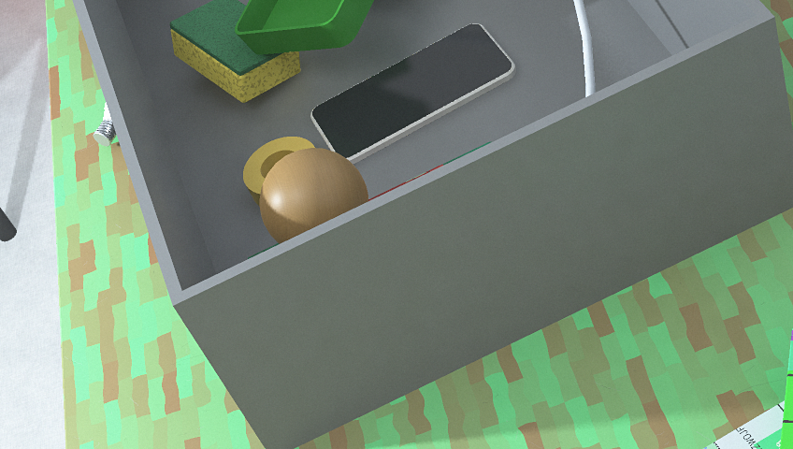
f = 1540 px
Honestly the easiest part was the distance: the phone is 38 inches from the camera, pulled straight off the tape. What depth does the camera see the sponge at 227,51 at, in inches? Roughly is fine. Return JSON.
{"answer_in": 39}
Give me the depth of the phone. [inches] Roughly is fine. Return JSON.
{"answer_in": 38}
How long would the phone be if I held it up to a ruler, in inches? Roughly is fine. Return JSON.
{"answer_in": 5}
